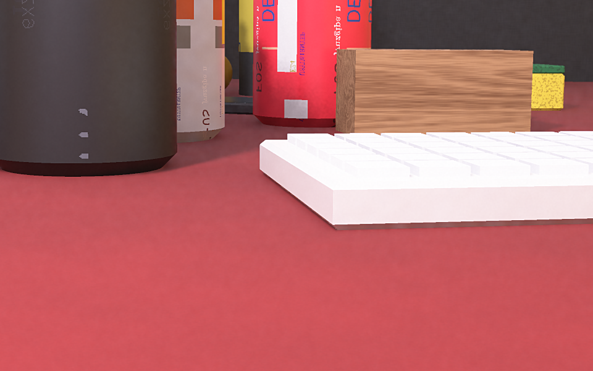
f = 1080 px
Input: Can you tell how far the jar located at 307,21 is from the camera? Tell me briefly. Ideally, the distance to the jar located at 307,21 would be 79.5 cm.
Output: Maybe 64.3 cm.
